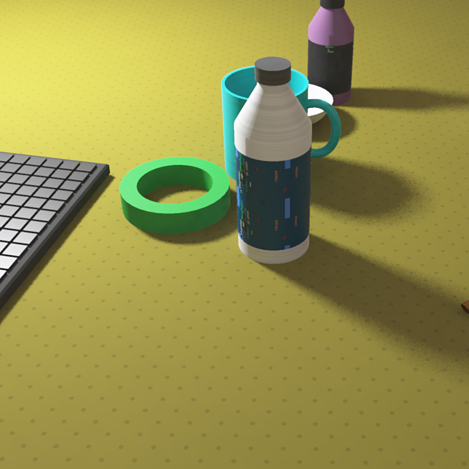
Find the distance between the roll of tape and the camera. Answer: 74 cm
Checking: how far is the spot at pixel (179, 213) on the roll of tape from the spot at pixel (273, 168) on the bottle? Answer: 12.8 cm
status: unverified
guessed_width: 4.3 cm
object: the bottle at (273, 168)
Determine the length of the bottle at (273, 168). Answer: 18.6 cm
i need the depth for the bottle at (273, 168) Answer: 65.8 cm
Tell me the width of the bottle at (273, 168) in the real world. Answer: 6.5 cm
